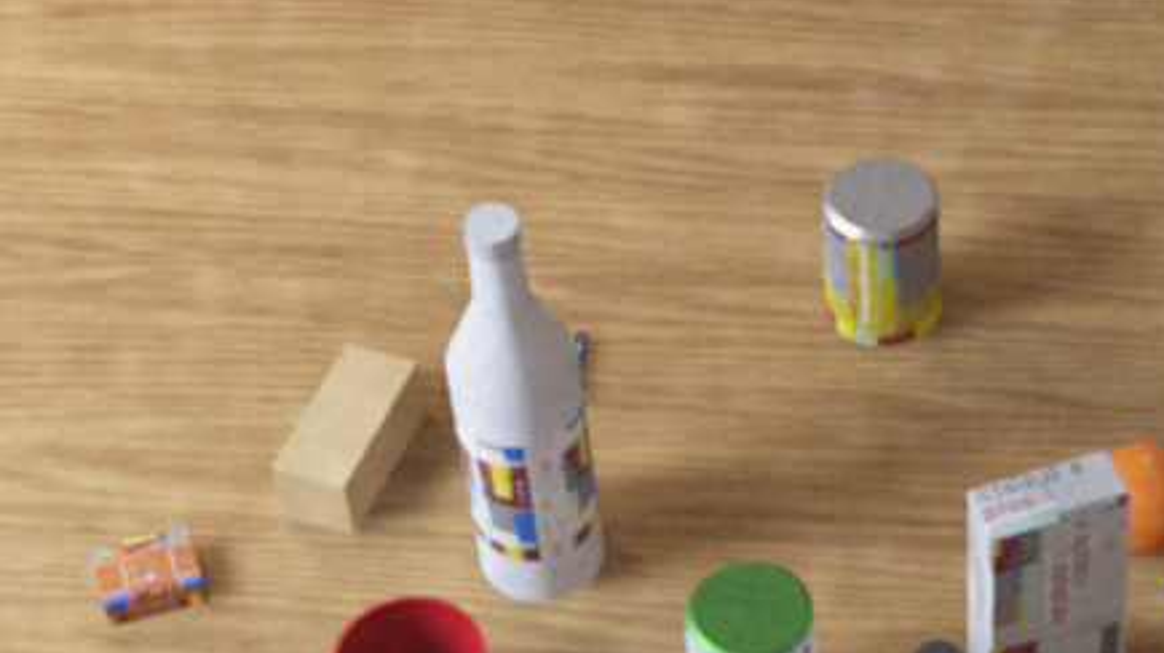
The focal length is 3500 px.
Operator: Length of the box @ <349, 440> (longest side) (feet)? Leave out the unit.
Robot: 0.4
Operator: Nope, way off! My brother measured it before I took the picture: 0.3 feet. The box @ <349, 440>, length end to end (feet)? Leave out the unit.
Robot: 0.3
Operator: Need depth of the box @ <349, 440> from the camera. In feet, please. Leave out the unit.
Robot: 5.5
